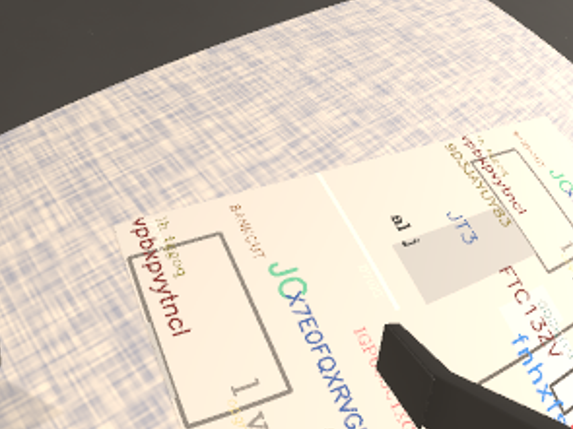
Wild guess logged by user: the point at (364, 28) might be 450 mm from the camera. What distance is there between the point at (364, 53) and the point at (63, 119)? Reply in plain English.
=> The distance from the point at (364, 53) to the point at (63, 119) is 197 mm.
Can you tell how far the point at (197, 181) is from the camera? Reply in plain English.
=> Seen from the camera, the point at (197, 181) lies at a depth of 246 mm.
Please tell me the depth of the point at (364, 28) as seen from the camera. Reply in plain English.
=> The distance from the camera to the point at (364, 28) is 356 mm.
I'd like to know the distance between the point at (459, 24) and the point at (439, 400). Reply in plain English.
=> The point at (459, 24) and the point at (439, 400) are 352 mm apart.
